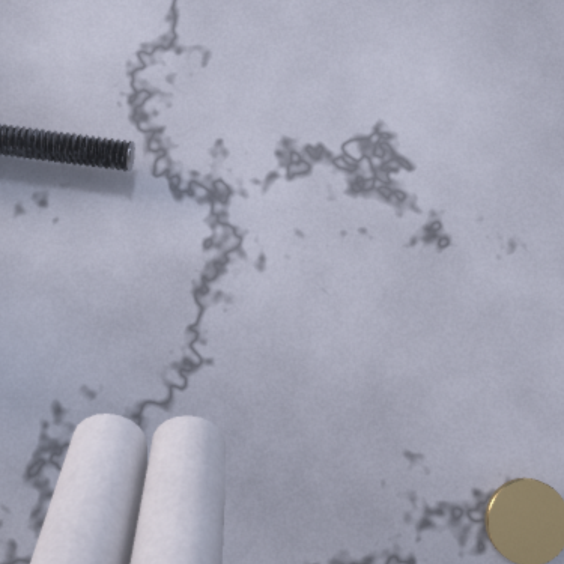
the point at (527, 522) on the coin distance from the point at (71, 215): 140 mm
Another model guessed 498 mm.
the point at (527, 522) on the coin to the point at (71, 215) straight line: 140 mm
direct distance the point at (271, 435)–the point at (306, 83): 93 mm
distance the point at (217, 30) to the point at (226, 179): 41 mm
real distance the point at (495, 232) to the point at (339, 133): 49 mm
